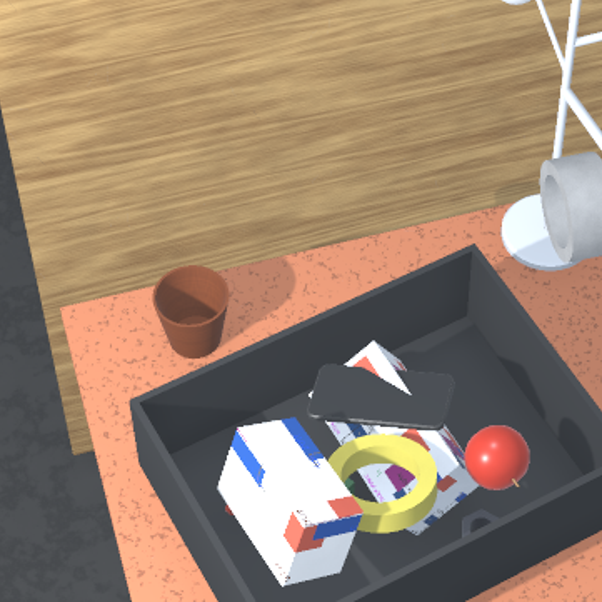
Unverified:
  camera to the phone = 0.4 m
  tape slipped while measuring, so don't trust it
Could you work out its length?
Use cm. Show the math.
Distance ≈ 197.7 cm
Endpoints: (314, 391), (448, 403)
Size in the image = √((448 - 314)² + (403 - 391)²) = 135 px
Focal length ≈ 1970 px
Real size = distance · size in the image / focal length = 197.7 · 135 / 1970 = 13.5 cm
